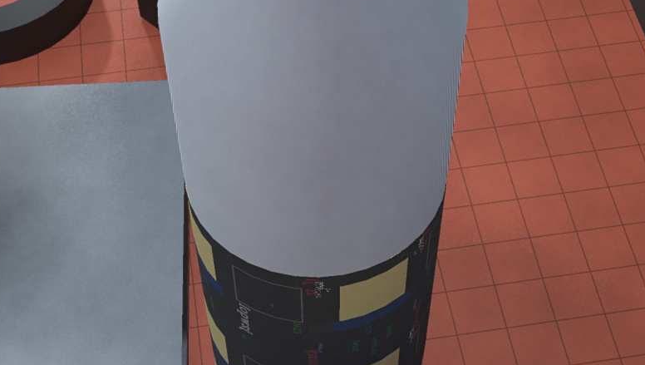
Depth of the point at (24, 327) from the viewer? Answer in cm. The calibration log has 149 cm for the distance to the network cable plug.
It's roughly 52 cm from the lens.
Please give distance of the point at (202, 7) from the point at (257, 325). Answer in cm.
Around 13 cm, point to point.
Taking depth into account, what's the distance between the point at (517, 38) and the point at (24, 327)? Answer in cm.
Around 30 cm, point to point.
